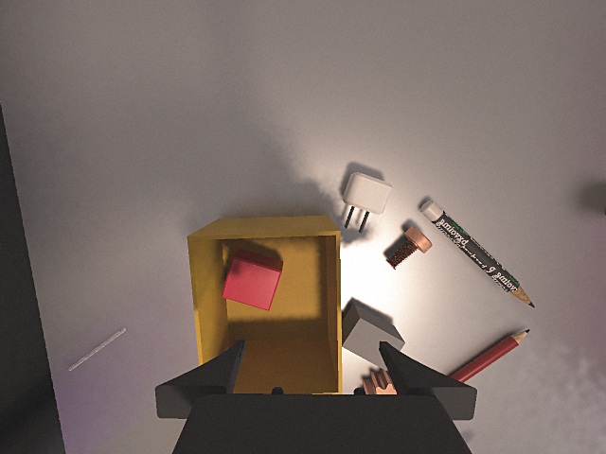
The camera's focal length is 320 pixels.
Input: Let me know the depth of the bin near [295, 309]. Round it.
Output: 11 inches.
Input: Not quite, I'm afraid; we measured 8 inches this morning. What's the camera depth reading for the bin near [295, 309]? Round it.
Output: 8 inches.
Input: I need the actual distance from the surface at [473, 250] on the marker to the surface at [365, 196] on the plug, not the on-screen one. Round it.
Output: 3 inches.
